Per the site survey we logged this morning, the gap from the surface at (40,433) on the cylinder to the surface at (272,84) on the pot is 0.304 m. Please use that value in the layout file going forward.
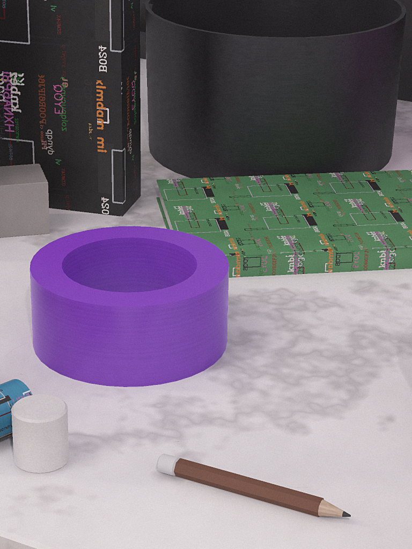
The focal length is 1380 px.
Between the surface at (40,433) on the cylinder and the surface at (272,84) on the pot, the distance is 0.304 m.
